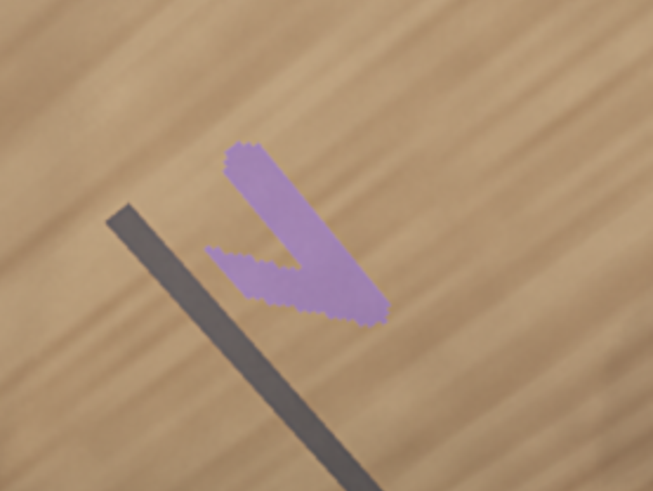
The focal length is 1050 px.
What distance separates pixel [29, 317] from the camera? 11.6 cm.
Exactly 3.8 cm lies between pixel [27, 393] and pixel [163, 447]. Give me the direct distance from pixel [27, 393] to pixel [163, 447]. 3.8 cm.
